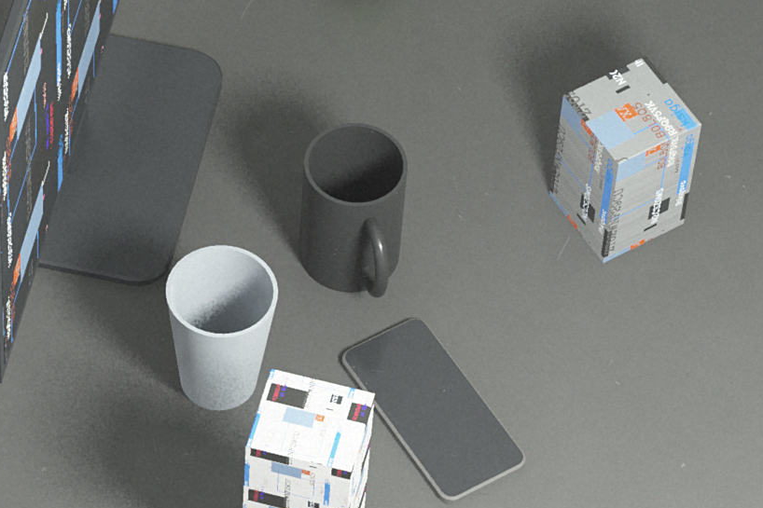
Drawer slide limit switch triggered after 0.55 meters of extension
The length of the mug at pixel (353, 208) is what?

0.13 meters.

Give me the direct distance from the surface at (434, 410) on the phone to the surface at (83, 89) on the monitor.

0.34 meters.

